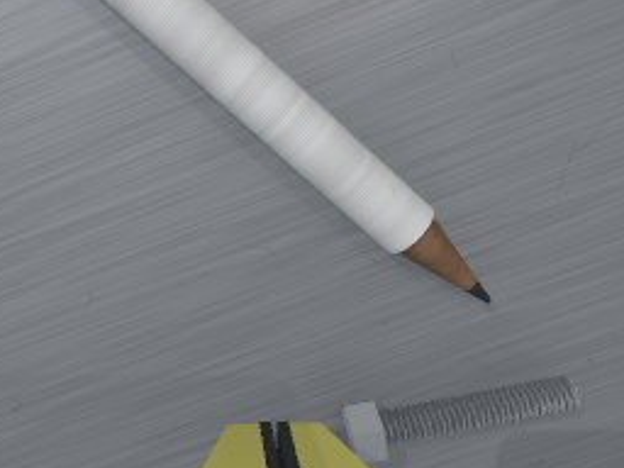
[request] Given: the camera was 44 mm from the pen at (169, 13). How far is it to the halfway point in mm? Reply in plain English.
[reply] It works out to 22 mm.
